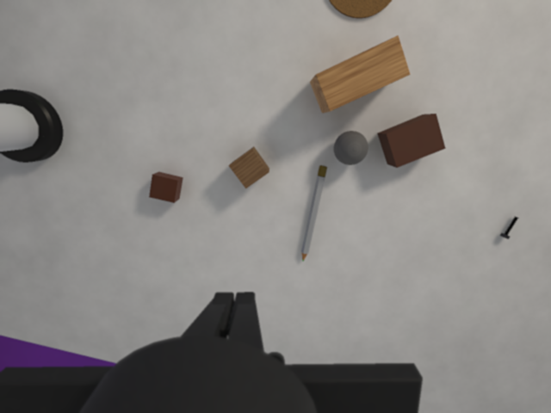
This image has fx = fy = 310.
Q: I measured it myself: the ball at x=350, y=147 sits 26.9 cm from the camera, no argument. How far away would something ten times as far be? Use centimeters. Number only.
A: 269
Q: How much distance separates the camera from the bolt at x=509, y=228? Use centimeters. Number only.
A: 31.6
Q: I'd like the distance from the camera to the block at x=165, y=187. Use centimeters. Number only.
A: 29.2
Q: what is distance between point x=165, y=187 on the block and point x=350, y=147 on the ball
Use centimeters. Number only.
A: 17.6
